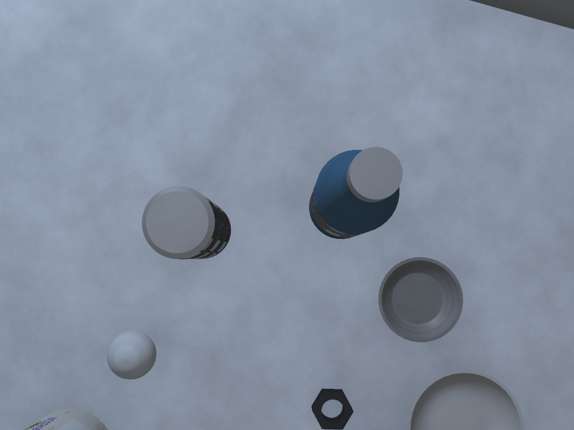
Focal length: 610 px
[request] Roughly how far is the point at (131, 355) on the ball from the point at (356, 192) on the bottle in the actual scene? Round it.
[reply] Approx. 11 in
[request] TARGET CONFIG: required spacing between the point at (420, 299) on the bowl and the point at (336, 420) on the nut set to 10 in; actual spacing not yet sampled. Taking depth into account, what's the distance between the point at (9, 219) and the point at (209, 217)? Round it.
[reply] Approx. 10 in
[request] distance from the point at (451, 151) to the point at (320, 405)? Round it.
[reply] Approx. 10 in
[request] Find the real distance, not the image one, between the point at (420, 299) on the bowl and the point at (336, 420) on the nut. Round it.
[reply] Approx. 5 in
